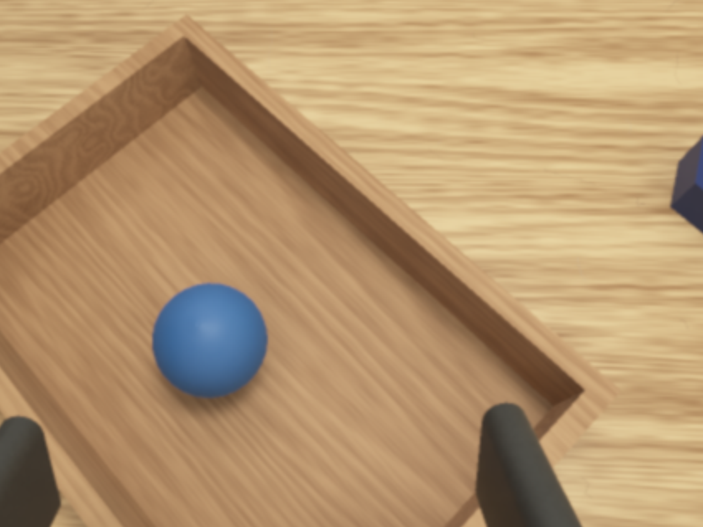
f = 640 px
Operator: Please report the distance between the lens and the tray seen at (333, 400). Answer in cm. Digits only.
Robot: 23.2
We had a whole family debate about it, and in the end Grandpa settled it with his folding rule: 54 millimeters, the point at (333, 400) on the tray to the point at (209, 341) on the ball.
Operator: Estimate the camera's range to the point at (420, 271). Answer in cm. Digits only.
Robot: 22.8
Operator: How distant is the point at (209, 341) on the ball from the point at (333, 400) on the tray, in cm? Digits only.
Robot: 5.4
